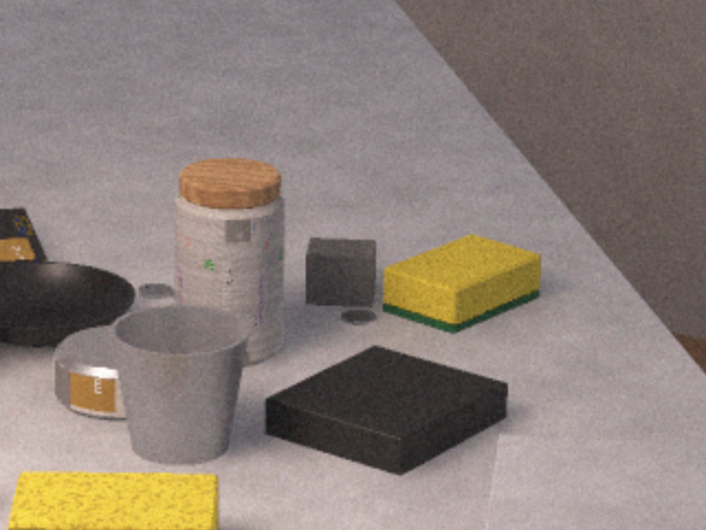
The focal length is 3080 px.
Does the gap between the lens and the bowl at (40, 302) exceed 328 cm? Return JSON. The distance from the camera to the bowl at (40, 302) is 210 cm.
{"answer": false}

